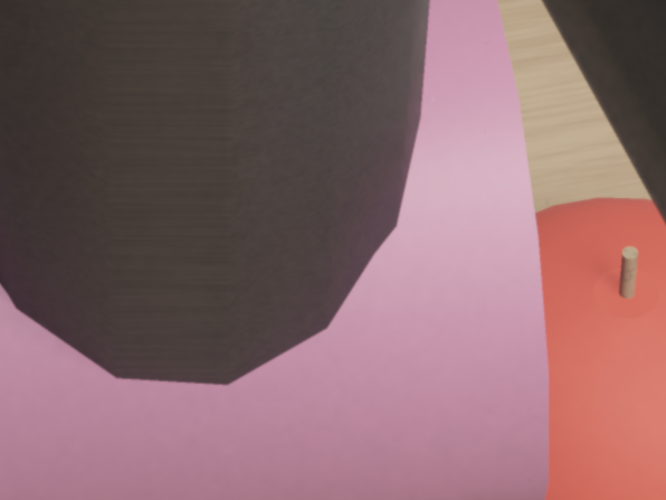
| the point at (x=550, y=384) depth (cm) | 75 |
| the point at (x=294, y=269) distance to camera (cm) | 58 |
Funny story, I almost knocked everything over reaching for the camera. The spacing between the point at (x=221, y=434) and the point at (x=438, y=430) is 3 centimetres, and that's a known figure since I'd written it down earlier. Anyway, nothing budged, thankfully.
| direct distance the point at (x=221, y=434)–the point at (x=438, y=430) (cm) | 3 |
